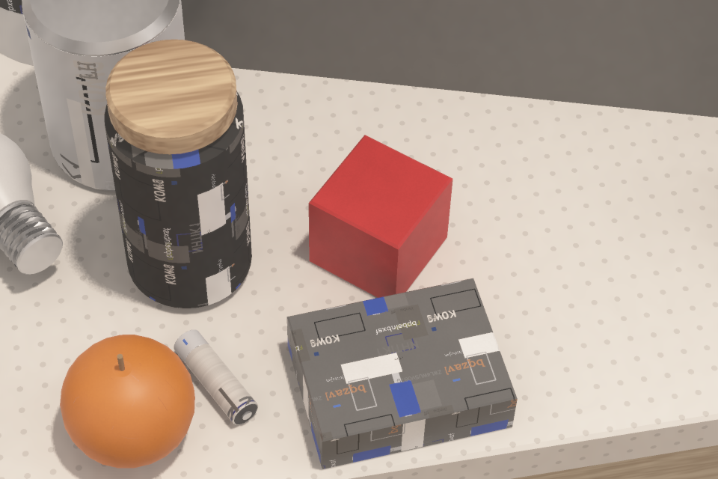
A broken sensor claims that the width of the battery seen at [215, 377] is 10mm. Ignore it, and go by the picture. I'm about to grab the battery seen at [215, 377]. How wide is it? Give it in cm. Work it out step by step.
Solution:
Depth ≈ 79.6 cm
Edges: (203, 386), (227, 367)
Apparent size = √((227 - 203)² + (386 - 367)²) = 31 px
Focal length ≈ 1720 px
True size = depth × apparent size / focal length = 79.6 × 31 / 1720 = 1.4 cm
